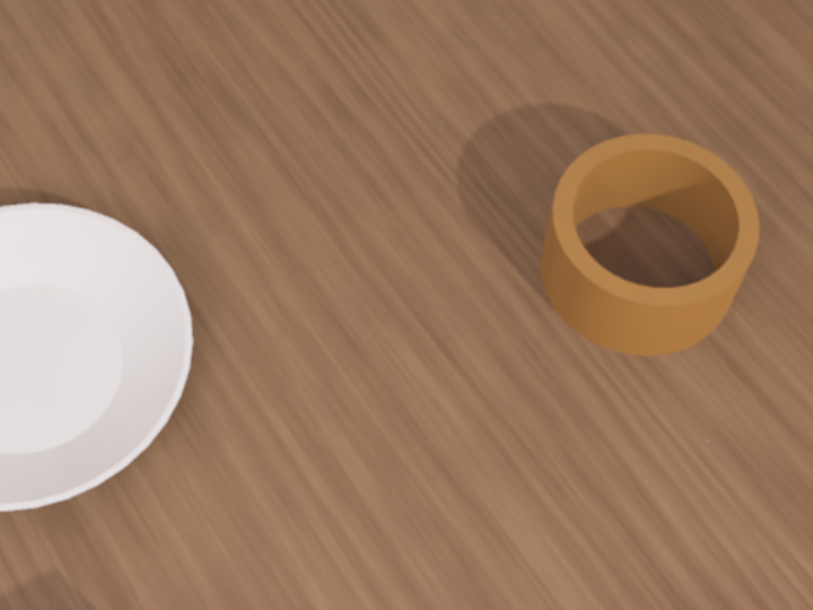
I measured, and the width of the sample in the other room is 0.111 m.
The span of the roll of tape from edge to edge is 0.091 m.
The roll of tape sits 0.666 m from the camera.
